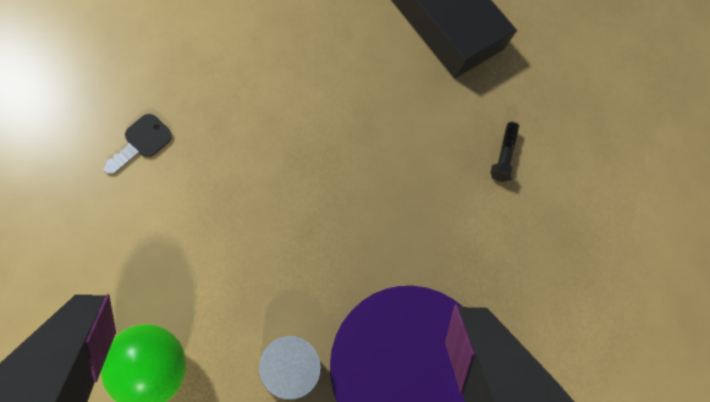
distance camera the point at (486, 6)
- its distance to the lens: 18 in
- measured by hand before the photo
18 in

